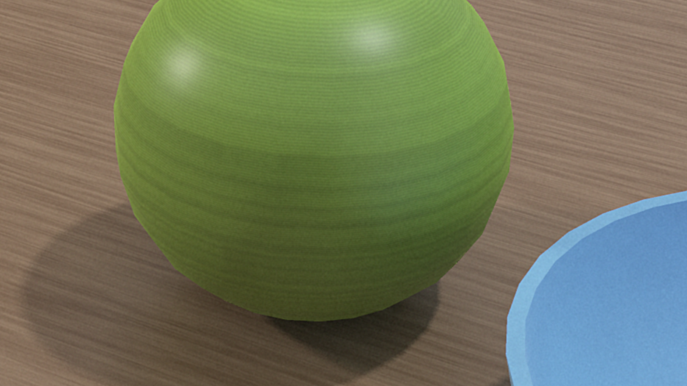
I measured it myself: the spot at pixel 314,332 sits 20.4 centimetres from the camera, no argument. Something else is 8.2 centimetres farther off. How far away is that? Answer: 28.6 centimetres
